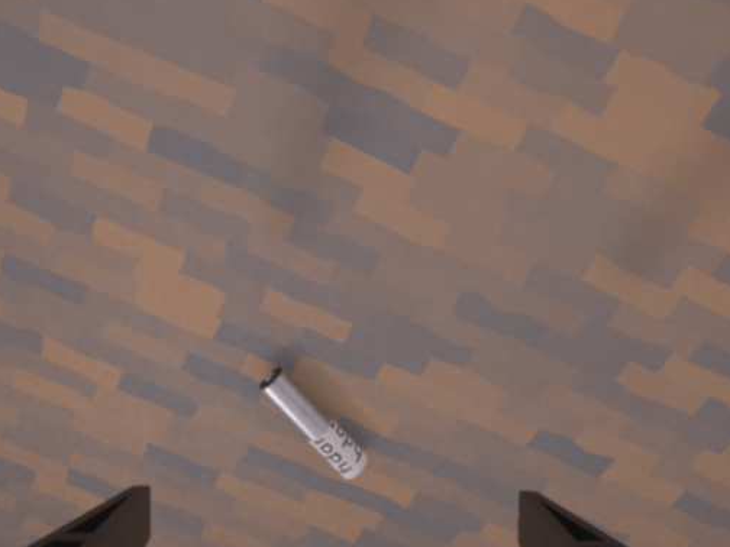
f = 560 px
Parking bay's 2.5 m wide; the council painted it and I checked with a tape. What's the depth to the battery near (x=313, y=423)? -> 0.179 m
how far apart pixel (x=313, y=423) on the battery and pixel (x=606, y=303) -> 0.097 m
